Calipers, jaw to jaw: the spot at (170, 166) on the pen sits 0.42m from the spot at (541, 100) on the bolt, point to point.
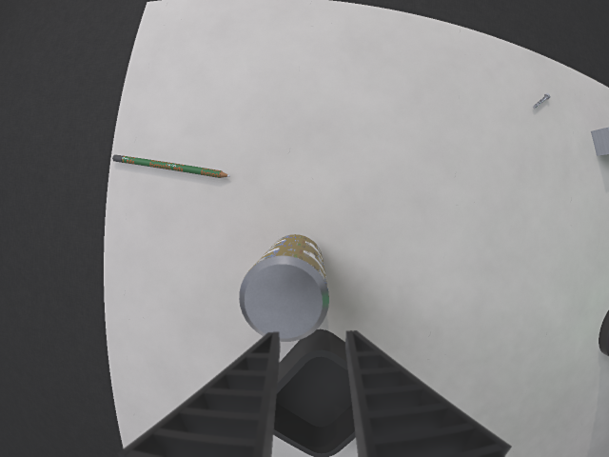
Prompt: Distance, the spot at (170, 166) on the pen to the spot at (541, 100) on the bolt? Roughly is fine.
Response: 0.42m.

